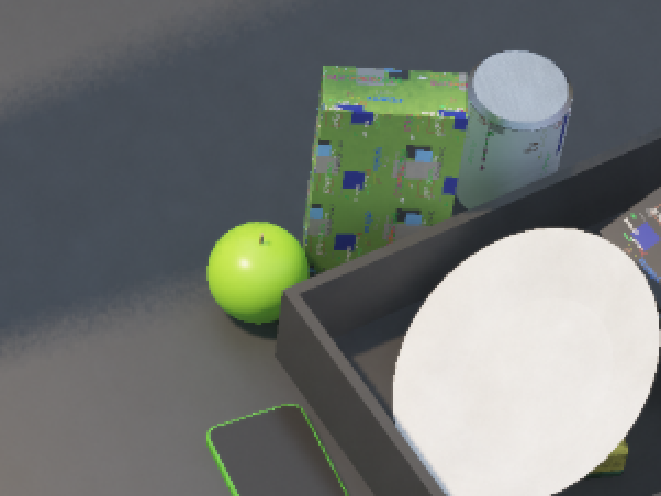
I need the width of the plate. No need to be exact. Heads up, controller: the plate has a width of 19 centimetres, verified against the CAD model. 19 centimetres
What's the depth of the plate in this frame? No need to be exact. ~204 centimetres
